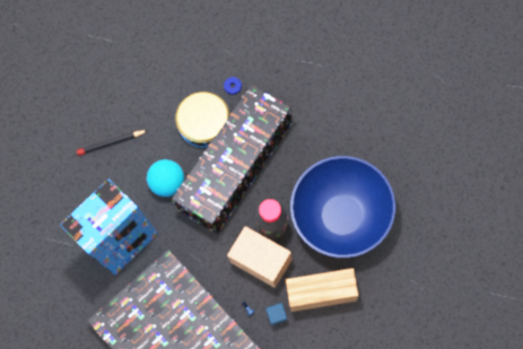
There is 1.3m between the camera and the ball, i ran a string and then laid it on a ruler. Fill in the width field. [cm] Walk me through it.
Distance from the camera = 130.0 cm (given)
Edges: (152, 190), (178, 165)
Size in pixels = √((178 − 152)² + (190 − 165)²) = 36 px
Focal length ≈ 880 px
Actual size = distance from the camera × size in pixels ÷ focal length = 130.0 × 36 ÷ 880 = 5.3 cm
